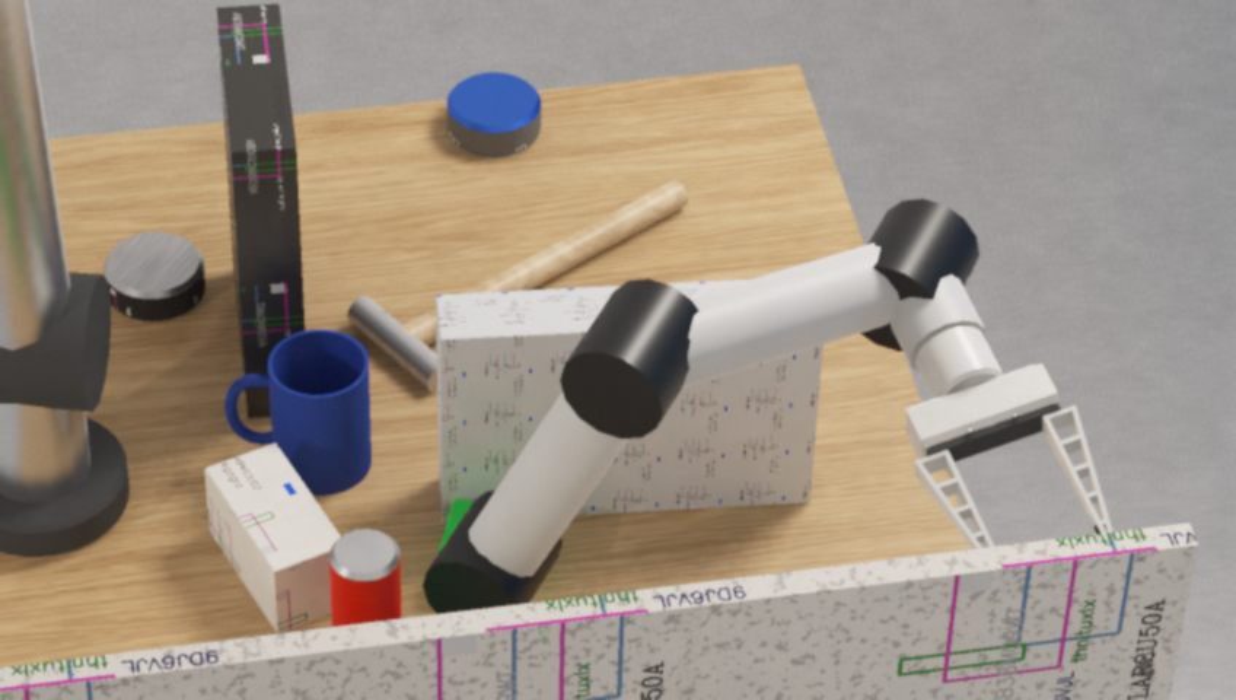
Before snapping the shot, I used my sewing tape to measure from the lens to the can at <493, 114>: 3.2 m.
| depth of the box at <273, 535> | 2.8 m |
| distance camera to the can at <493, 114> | 3.2 m |
